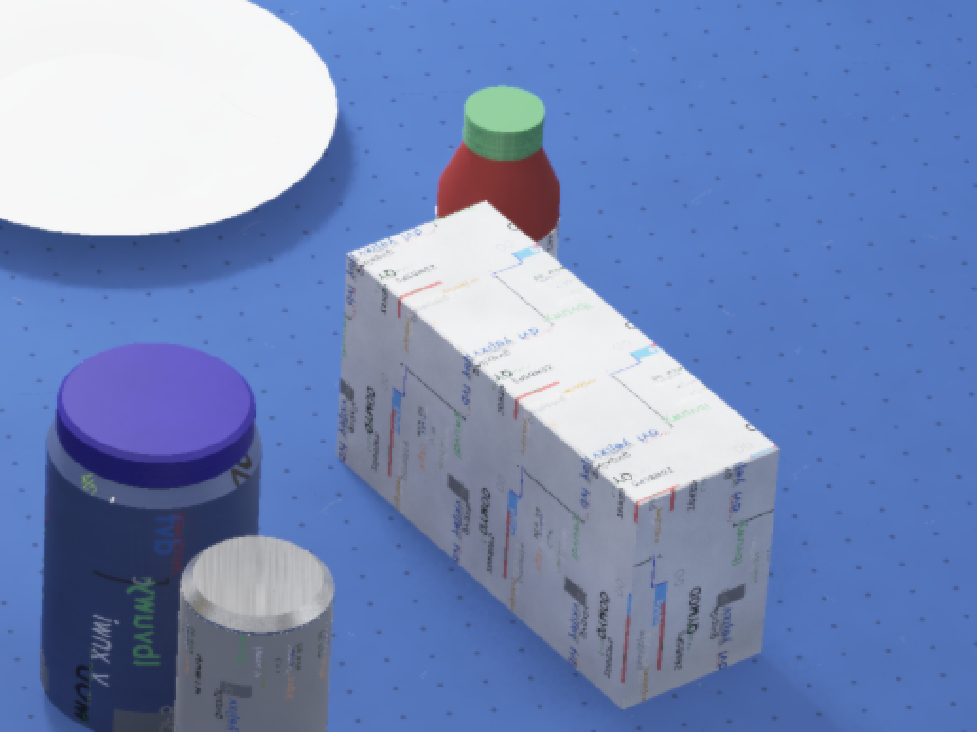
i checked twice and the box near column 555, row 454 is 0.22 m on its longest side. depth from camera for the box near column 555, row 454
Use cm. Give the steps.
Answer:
Physical span ≈ 22.0 cm, as given
Endpoints: (347, 265), (762, 633)
Apparent span = √((762 − 347)² + (633 − 265)²) = 555 px
Focal length ≈ 9270 px
Depth = focal length × physical span / apparent span = 9270 × 22.0 / 555 = 367.5 cm
